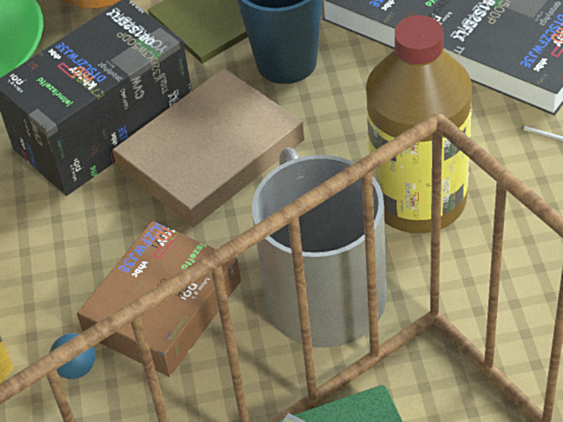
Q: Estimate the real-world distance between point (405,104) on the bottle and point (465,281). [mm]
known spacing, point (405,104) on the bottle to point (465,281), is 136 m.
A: 136 m can't be right. It looks like about 136 mm.
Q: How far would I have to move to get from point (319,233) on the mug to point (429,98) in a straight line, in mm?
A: around 128 mm
